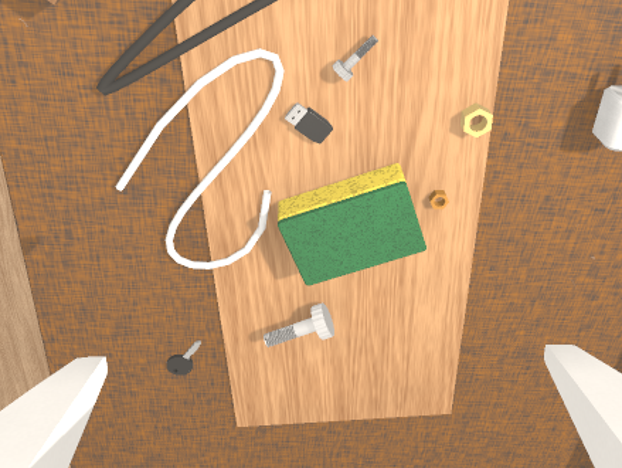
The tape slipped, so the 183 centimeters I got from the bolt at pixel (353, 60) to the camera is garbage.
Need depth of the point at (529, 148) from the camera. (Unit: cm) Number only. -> 43.4
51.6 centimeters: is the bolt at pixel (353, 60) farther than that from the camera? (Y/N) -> N
